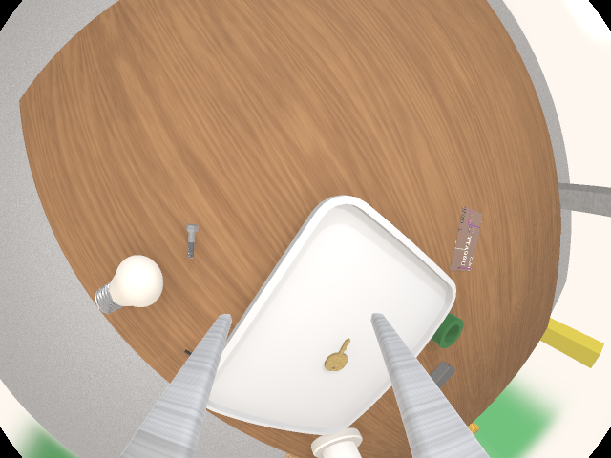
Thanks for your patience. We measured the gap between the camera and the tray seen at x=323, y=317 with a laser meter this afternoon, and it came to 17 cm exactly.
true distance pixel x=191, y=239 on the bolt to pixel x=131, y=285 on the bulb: 5 cm.
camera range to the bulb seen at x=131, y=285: 10 cm.
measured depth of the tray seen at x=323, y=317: 17 cm.
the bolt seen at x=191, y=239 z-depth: 14 cm.
